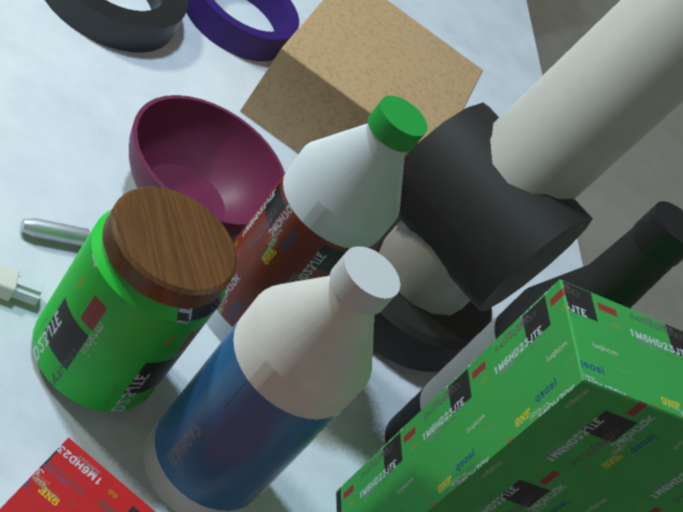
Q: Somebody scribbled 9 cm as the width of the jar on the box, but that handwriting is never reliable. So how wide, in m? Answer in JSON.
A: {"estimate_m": 0.074}
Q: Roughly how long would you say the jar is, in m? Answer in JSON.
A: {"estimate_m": 0.126}
